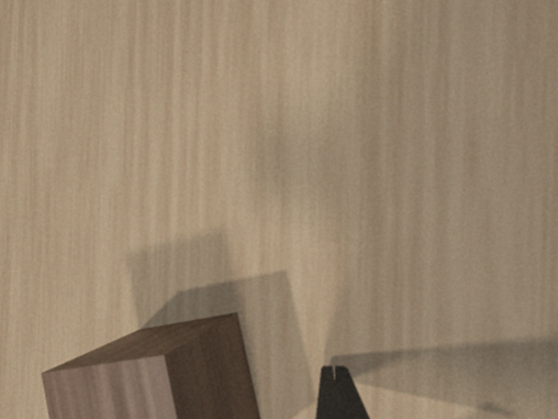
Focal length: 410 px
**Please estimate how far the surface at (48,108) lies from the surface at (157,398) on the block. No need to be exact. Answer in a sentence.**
It comes to 0.1 m.

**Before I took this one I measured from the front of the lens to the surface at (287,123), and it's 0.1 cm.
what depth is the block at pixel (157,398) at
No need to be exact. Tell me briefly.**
About 0.08 m.

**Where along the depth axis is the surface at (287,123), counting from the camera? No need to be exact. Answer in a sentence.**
About 0.1 m, going by the photo. Is 0.1 cm a typo?

